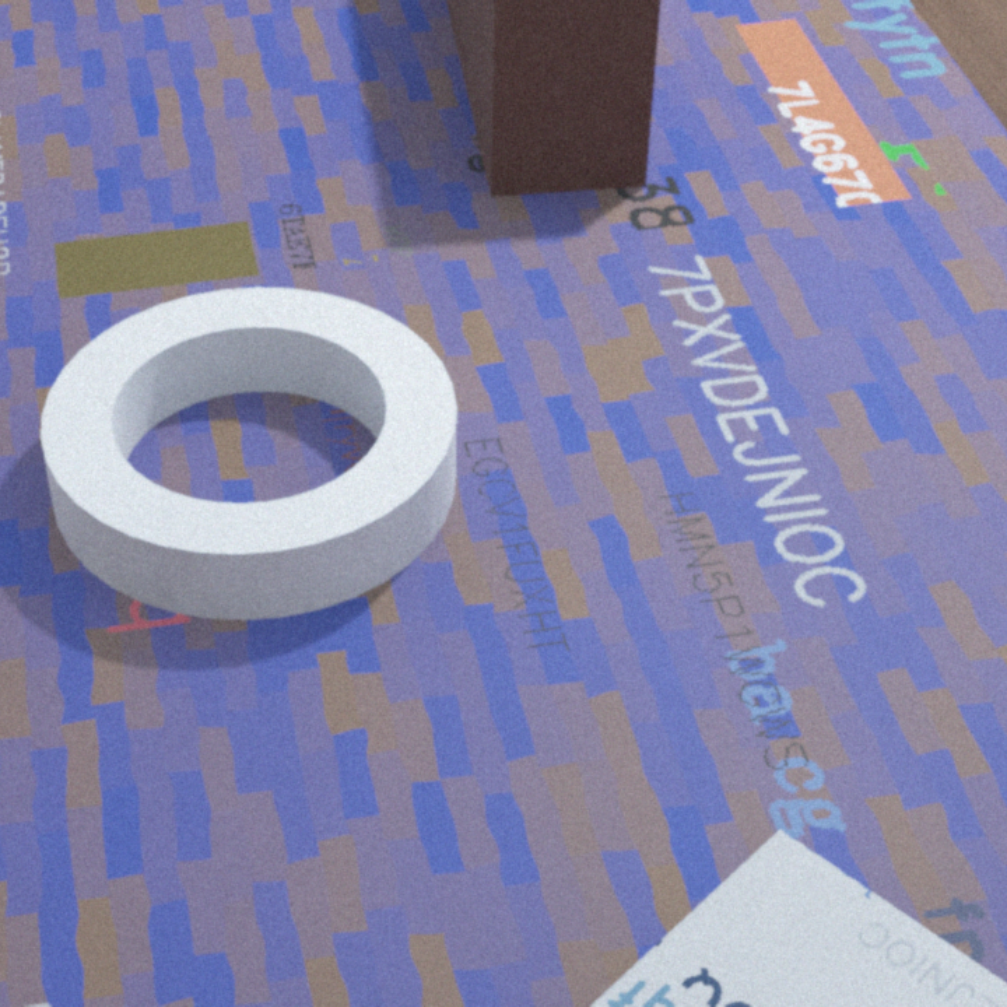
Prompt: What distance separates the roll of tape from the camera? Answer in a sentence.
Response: The camera is separated from the roll of tape by 20.6 inches.

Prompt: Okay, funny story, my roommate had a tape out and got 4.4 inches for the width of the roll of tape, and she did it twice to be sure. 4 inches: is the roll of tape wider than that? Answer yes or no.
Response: yes

